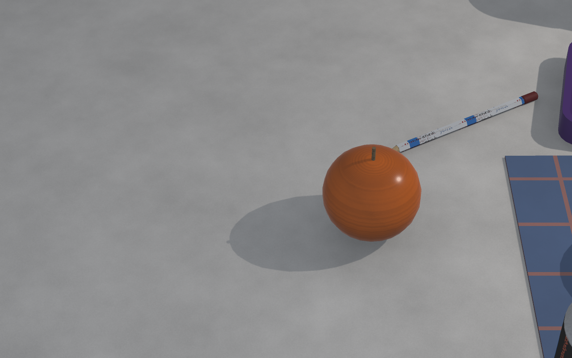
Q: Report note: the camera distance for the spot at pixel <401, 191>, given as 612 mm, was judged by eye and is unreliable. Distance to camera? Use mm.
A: 695 mm.
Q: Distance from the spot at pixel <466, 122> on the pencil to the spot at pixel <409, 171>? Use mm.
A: 126 mm.
